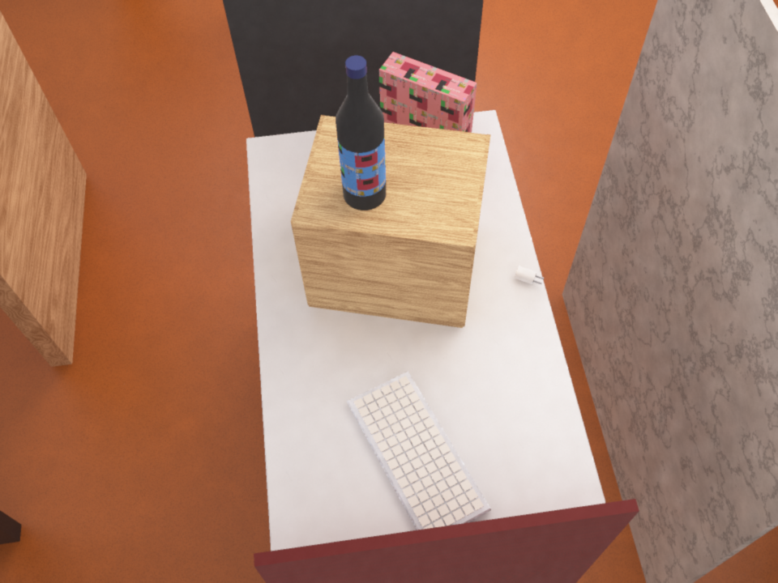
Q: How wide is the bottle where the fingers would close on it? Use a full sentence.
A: Edge to edge, the bottle spans 0.07 m.
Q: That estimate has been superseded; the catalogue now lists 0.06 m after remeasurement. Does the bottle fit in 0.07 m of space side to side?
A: Yes.
